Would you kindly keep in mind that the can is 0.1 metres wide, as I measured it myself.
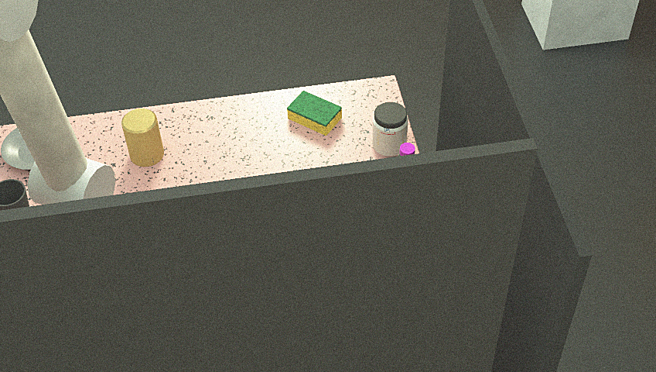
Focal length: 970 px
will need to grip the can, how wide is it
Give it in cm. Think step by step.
True size = 10.0 cm (from the question)
Answer: 10.0 cm
